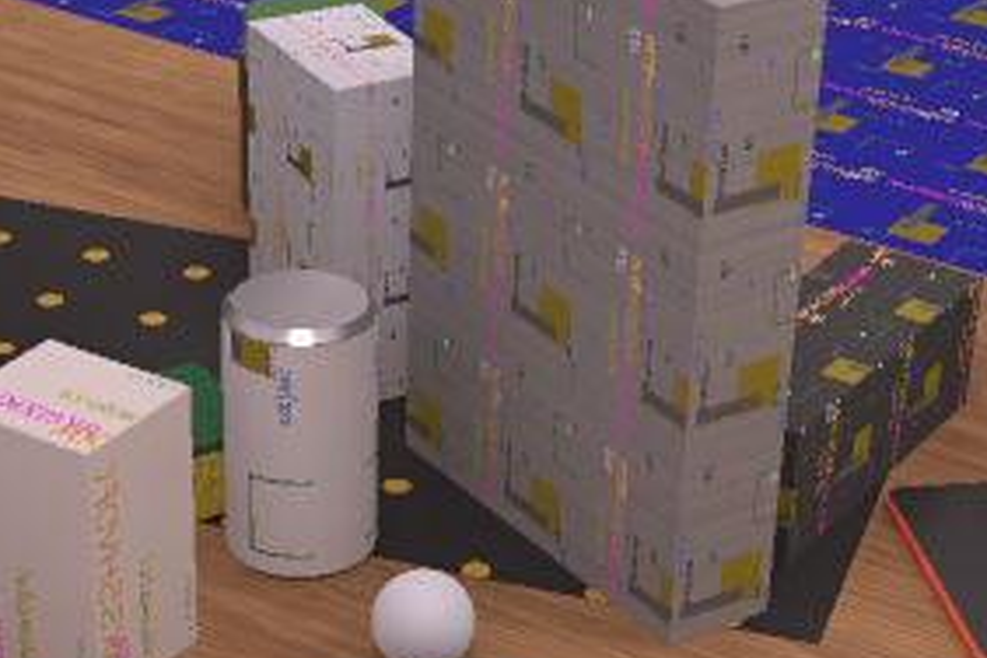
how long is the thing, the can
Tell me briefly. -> My estimate is 13.3 centimeters.
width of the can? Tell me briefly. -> 6.4 centimeters or so.
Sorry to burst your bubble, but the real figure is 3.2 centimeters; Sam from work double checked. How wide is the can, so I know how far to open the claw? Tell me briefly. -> 3.2 centimeters wide.
